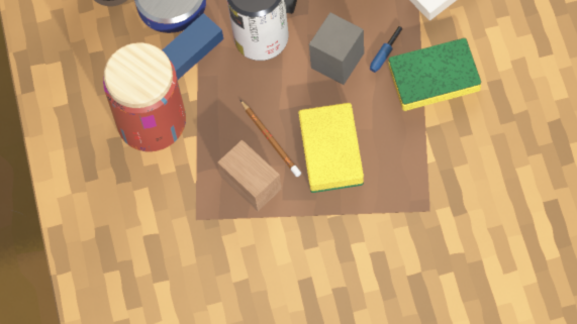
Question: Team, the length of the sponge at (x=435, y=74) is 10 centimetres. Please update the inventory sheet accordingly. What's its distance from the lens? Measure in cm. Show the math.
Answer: Physical size = 10.0 cm, as given
Endpoints: (394, 84), (474, 63)
Size in pixels = √((474 − 394)² + (84 − 63)²) = 83 px
Focal length ≈ 1790 px
Distance from the camera = focal length × physical size / size in pixels = 1790 × 10.0 / 83 = 215.7 cm
